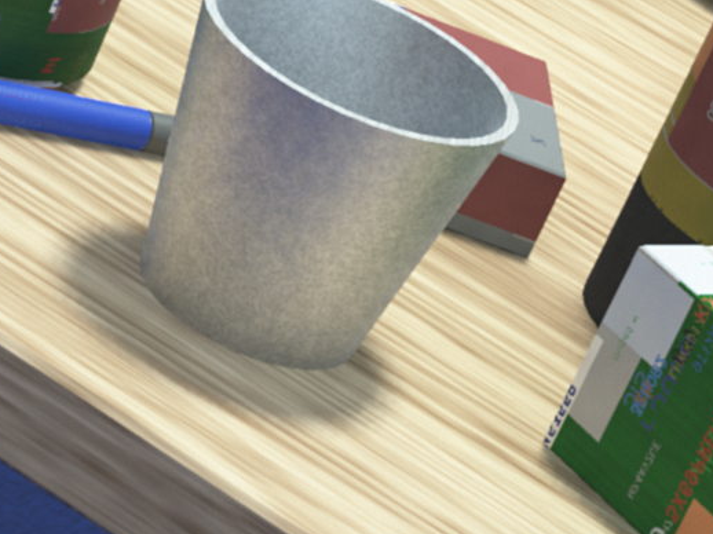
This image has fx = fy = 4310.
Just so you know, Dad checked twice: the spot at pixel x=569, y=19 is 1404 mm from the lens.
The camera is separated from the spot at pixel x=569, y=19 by 1404 mm.
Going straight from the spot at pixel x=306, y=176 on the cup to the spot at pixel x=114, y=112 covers 117 mm.
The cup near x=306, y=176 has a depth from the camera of 1059 mm.
